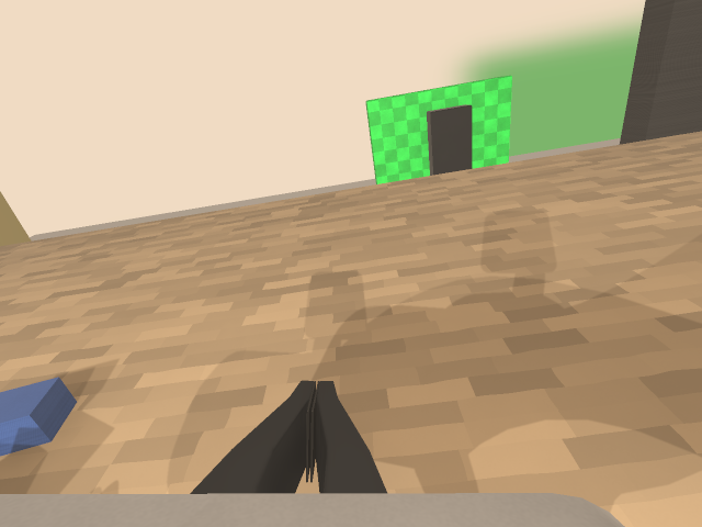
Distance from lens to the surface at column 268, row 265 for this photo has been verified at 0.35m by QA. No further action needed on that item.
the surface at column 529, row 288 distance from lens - 0.242m
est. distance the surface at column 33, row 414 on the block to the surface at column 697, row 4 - 1.335m
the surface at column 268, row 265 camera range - 0.35m
